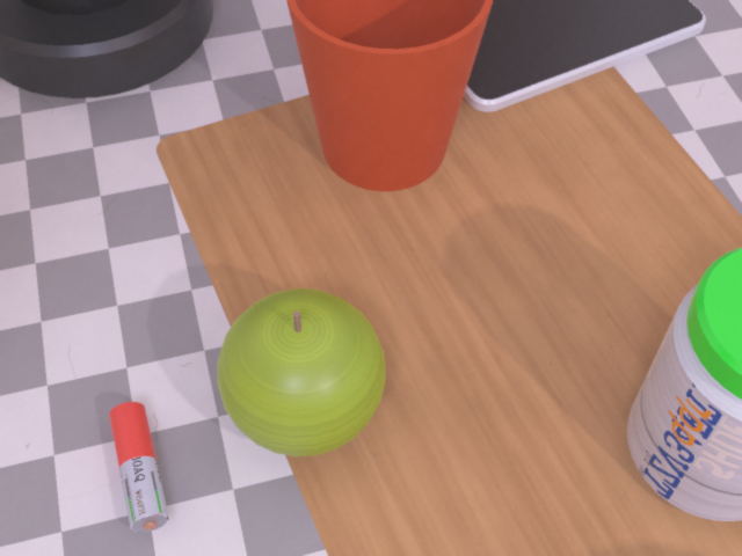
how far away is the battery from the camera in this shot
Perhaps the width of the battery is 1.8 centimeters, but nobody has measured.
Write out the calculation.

Real span ~ 1.4 cm
Edges: (119, 470), (155, 463)
Apparent span = sqrt((155 - 119)**2 + (470 - 463)**2) = 37 px
Focal length ~ 990 px
Distance from the camera = focal length * real span / apparent span = 990 * 1.4 / 37 = 37.5 cm
